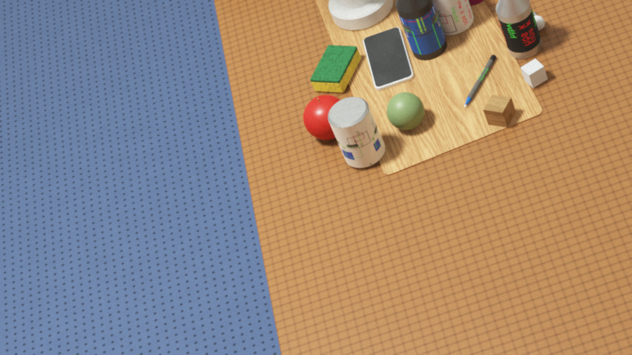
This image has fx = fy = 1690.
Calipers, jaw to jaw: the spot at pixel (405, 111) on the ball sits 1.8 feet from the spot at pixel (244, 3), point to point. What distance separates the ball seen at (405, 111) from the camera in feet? 8.9 feet.
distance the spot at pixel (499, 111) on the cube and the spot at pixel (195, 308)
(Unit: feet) 4.2 feet.
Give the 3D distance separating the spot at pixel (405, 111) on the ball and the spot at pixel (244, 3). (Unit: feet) 1.8 feet.
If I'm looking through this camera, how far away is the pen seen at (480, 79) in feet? 9.1 feet.
